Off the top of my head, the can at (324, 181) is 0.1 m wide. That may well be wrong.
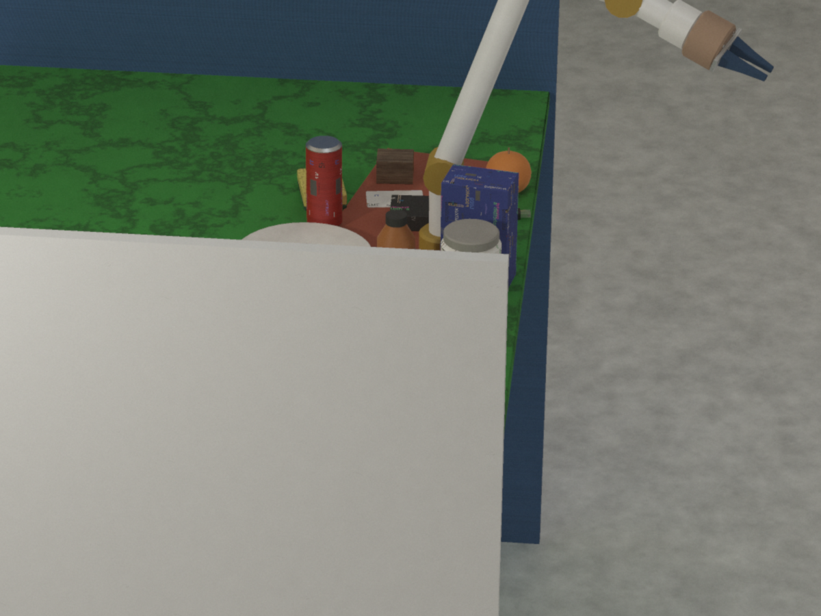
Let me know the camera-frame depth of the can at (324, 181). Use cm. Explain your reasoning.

Physical size ~ 5.2 cm
Opposite edges: (306, 181), (341, 180)
Size in pixels = sqrt((341 - 306)**2 + (181 - 180)**2) = 35 px
Focal length ~ 2600 px
Depth = focal length * physical size / size in pixels = 2600 * 5.2 / 35 = 386.3 cm
